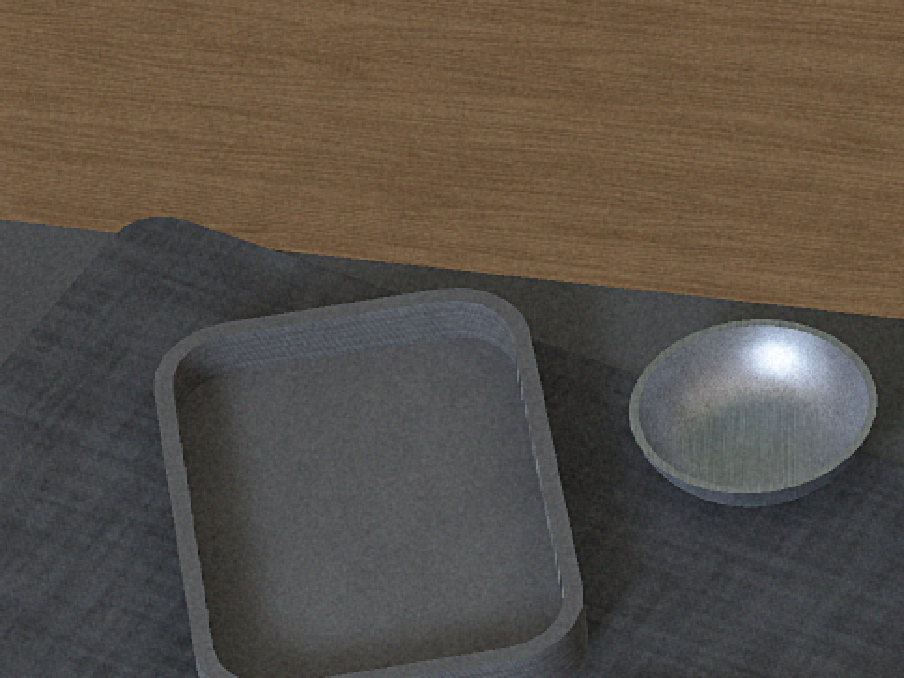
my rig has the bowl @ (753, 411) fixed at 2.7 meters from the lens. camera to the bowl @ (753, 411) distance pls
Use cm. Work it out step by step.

Depth ≈ 270.0 cm (your figure)
No estimate is needed, so the answer is 270.0 cm.
